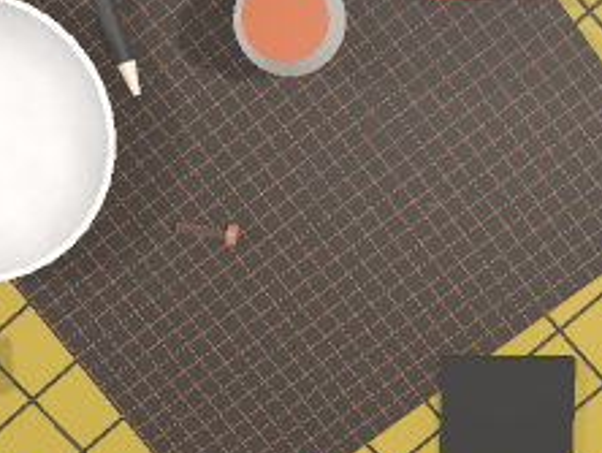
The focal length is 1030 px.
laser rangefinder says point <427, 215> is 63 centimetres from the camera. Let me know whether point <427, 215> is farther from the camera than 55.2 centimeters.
yes
